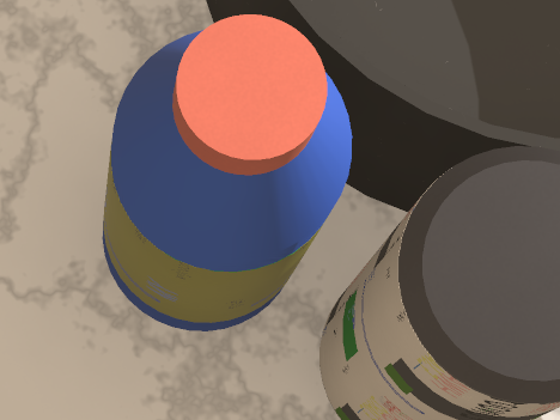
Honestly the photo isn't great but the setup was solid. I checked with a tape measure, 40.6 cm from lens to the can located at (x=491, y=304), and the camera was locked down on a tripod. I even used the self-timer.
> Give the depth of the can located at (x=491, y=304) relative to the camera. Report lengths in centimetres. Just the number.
40.6
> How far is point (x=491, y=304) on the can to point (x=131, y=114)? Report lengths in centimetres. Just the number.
8.8
